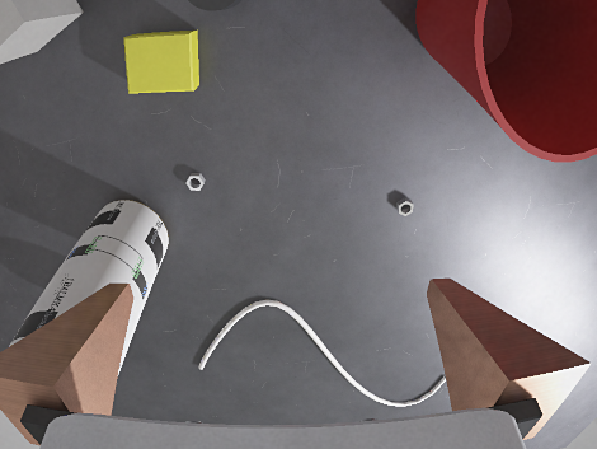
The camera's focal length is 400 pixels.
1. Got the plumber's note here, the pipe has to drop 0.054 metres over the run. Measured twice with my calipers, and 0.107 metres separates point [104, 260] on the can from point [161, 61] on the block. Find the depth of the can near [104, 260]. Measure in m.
0.191
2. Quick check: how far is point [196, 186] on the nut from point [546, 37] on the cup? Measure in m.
0.22
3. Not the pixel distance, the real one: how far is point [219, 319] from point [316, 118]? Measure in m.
0.173
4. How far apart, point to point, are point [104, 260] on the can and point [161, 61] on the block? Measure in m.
0.107
